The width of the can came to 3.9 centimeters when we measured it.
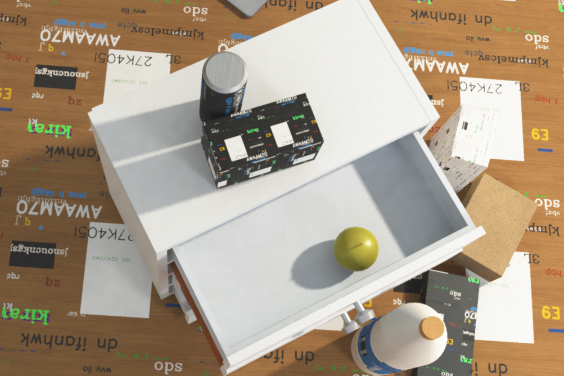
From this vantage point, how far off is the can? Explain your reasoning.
True span = 3.9 cm (from the question)
Edges: (201, 85), (244, 89)
Span in pixels = sqrt((244 - 201)^2 + (89 - 85)^2) = 43 px
Focal length: about 810 px
Depth = focal length * true span / span in pixels = 810 * 3.9 / 43 = 73.5 cm
